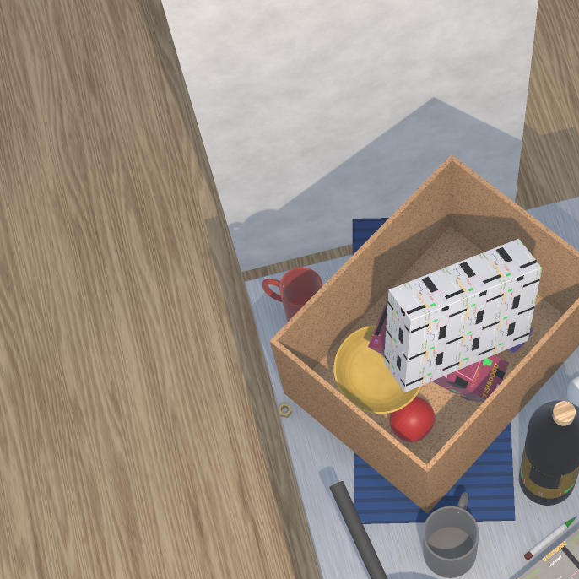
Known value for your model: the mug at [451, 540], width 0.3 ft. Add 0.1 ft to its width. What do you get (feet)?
0.4 ft

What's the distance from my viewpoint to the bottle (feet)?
7.2 ft

